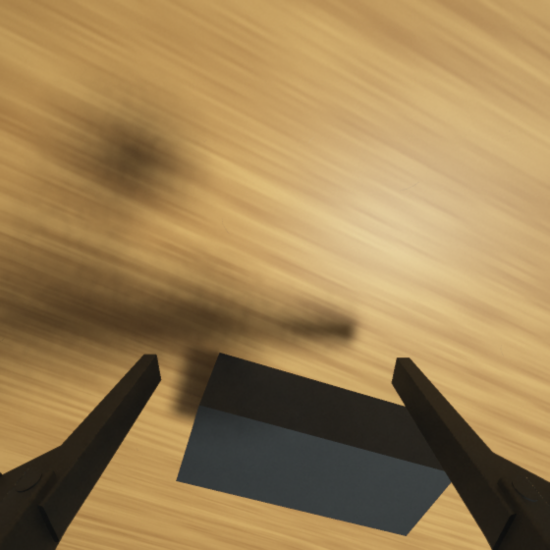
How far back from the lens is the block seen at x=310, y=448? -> Somewhere near 4.5 inches.
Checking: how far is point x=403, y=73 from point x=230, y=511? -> 11.9 inches
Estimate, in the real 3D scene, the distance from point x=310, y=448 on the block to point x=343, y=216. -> That's roughly 4.5 inches.
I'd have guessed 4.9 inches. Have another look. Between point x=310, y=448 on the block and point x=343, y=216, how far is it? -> Somewhere around 4.5 inches.
